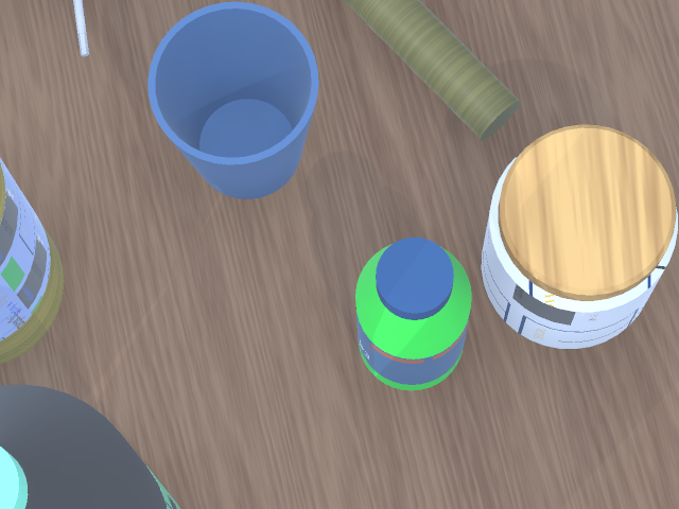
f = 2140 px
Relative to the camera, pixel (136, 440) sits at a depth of 935 mm.
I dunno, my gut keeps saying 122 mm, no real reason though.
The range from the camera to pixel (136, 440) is 935 mm.
